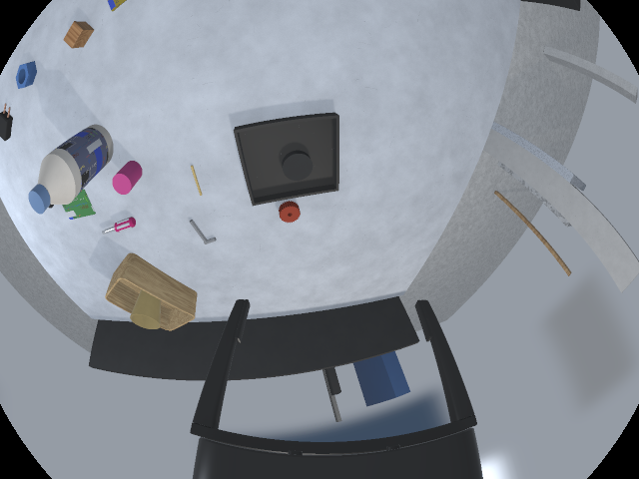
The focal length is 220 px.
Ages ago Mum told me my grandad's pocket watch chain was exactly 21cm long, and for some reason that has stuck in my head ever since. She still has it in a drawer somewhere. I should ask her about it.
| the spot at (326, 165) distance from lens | 31.6cm |
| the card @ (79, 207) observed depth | 22.9cm |
